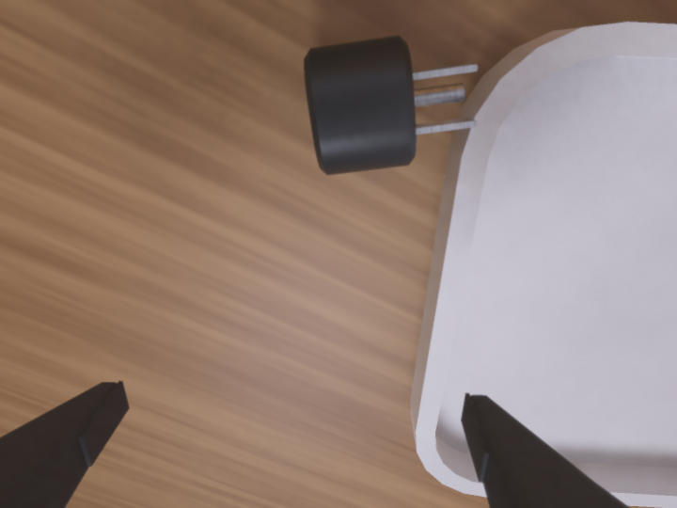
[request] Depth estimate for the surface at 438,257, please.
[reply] approx. 136 mm
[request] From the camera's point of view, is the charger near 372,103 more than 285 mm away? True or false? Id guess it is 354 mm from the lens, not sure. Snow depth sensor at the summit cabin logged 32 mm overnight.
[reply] false
